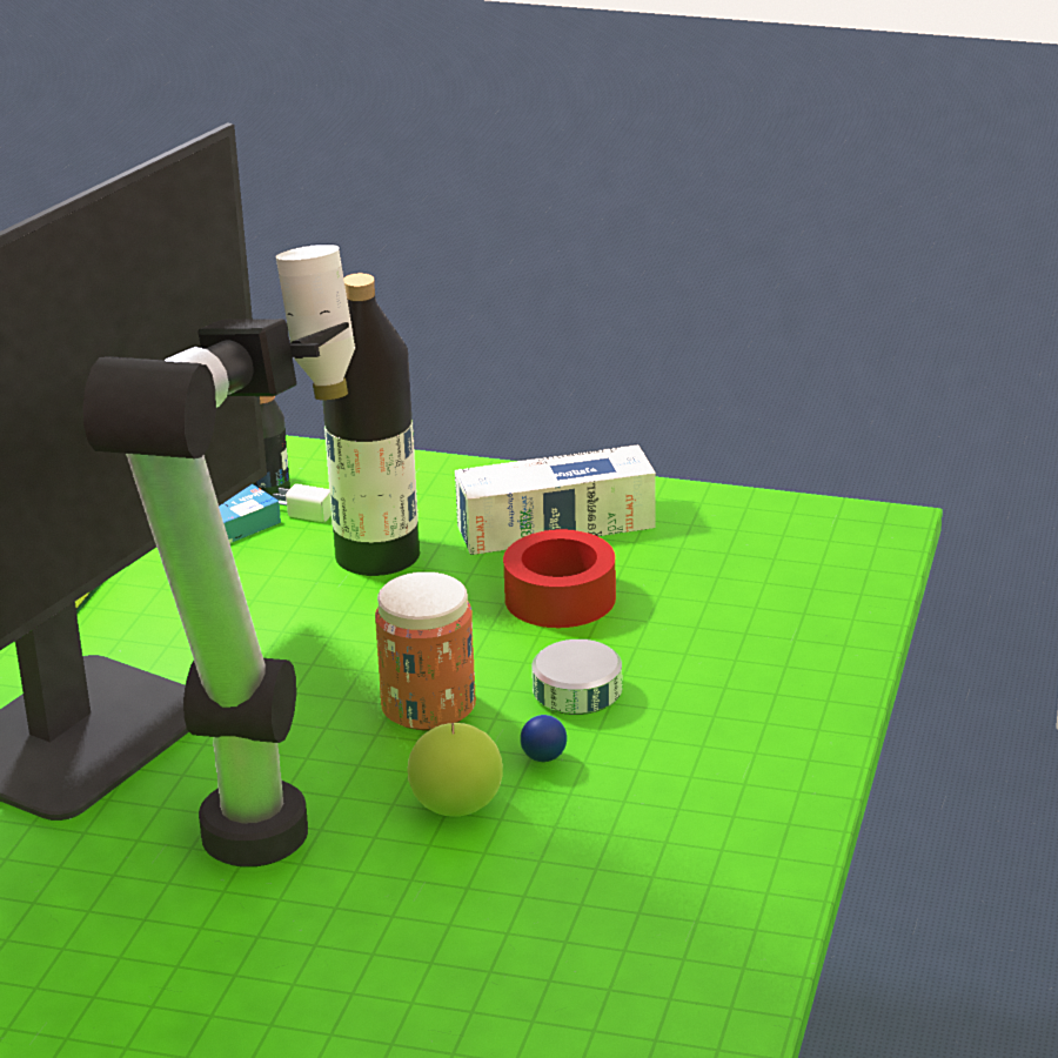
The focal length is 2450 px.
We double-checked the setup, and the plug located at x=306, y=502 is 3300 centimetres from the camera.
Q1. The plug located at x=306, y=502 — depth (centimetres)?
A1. Roughly 259 centimetres. The 3300 centimetres figure must have the wrong number or unit.

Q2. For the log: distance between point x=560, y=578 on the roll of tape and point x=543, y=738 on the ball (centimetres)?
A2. 25 centimetres.

